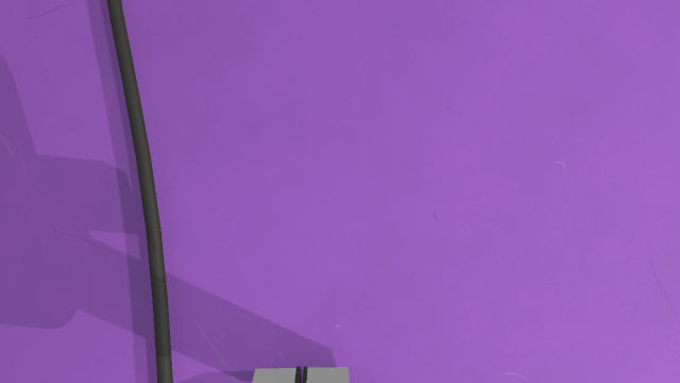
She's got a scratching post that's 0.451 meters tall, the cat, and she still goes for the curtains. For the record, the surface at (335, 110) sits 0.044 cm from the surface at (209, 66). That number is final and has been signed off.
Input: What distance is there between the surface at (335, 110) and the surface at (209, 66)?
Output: 0.044 cm can't be right. It looks like about 0.044 meters.
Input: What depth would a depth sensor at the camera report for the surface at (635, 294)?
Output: 0.134 meters.
